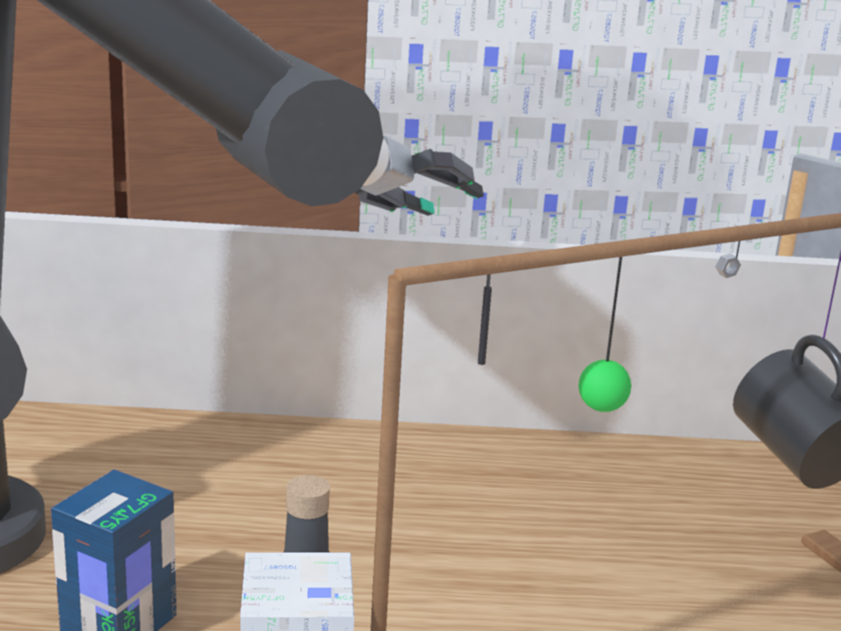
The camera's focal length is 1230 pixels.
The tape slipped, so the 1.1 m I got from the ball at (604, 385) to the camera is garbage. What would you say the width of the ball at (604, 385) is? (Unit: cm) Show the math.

Distance from the camera ≈ 91.6 cm
Edges: (581, 373), (628, 397)
Span in pixels = √((628 − 581)² + (397 − 373)²) = 53 px
Actual span = distance from the camera × span in pixels ÷ focal length = 91.6 × 53 ÷ 1230 = 3.9 cm
